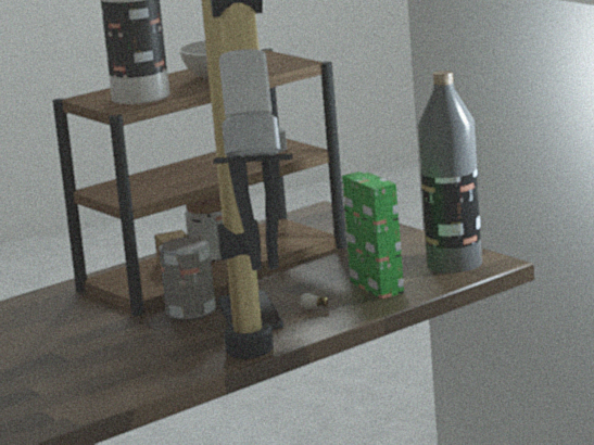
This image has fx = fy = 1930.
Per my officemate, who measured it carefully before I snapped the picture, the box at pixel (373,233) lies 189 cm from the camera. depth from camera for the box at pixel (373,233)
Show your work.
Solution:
Depth = 189.0 cm (given)
No estimate is needed, so the answer is 189.0 cm.
